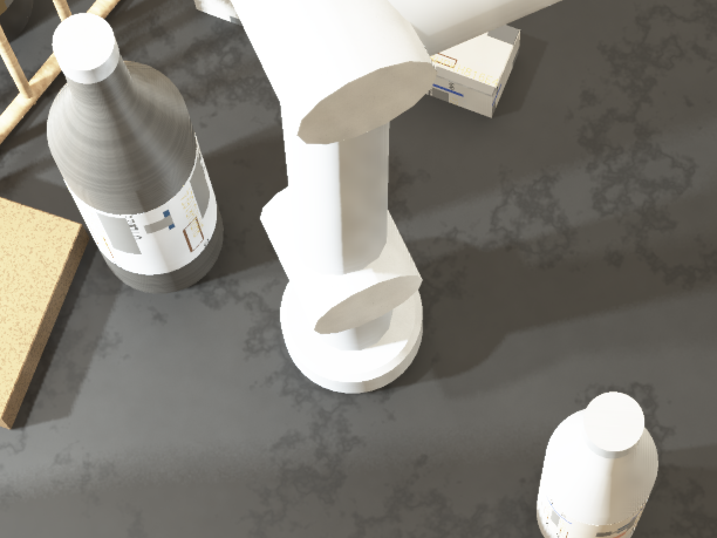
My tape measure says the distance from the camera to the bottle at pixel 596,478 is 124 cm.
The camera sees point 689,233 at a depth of 148 cm.
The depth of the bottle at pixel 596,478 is 124 cm.
